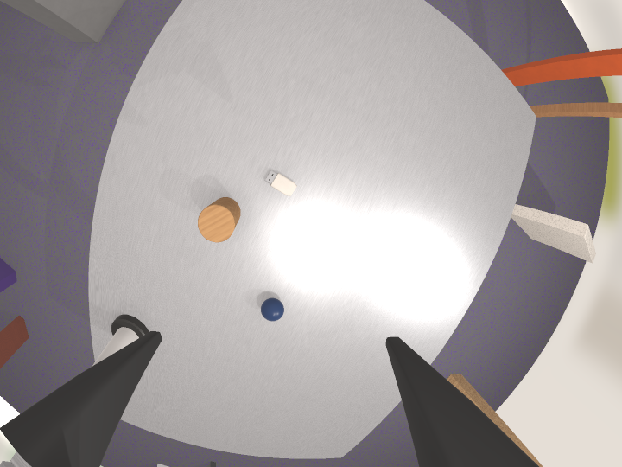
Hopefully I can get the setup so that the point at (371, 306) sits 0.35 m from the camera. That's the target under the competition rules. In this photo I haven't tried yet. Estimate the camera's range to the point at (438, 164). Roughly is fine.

0.4 m

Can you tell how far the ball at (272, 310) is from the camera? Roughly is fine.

0.37 m

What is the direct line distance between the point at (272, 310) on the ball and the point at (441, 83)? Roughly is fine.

0.52 m

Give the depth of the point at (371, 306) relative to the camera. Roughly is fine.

0.45 m

